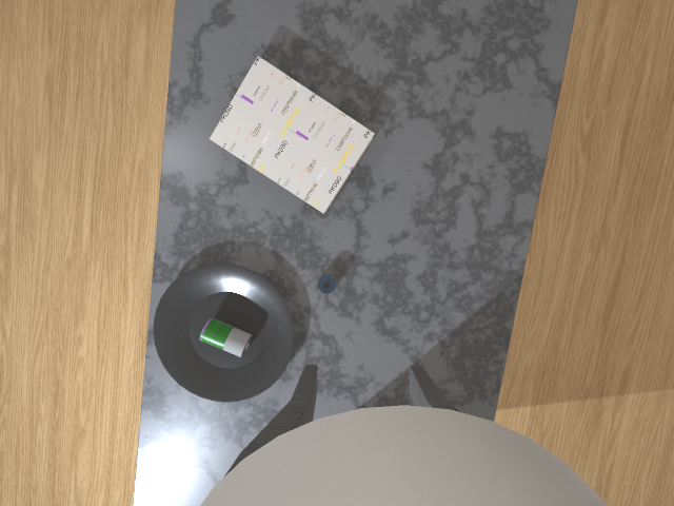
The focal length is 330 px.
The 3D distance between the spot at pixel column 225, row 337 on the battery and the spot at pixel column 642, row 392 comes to 1413 millimeters.
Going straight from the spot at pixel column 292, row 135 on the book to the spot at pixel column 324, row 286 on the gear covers 202 millimeters.
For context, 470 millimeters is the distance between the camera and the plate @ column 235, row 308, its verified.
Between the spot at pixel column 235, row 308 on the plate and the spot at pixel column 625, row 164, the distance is 1254 millimeters.
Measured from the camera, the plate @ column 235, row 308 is 470 millimeters away.
